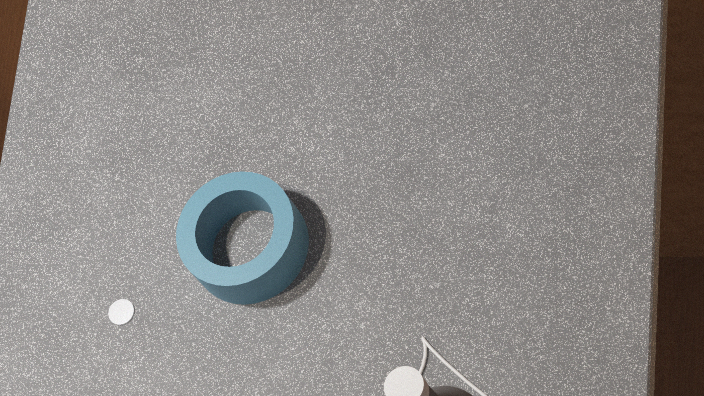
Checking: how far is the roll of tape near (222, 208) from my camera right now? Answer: 6.3 ft
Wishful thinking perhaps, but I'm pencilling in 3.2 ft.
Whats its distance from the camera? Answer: 6.3 ft
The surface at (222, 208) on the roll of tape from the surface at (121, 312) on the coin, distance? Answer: 0.4 ft
